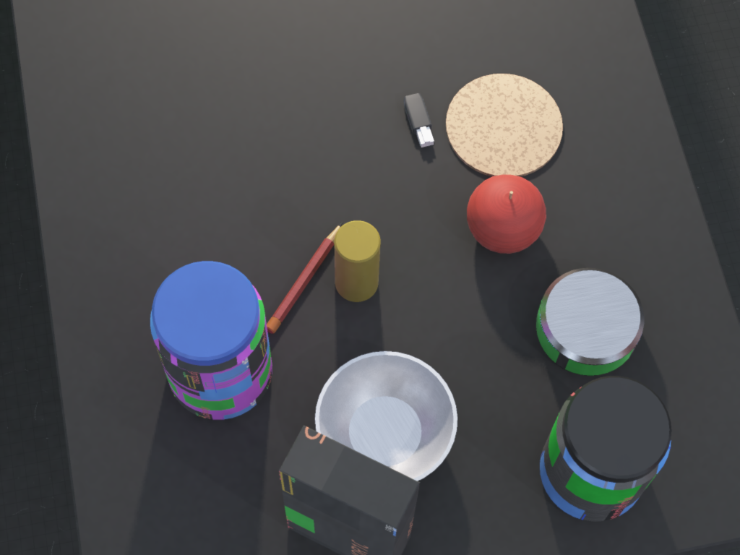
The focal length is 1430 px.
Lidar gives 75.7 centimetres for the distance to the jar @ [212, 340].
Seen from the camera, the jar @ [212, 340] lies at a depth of 75.7 centimetres.
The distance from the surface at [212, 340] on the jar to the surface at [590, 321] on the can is 23.1 centimetres.
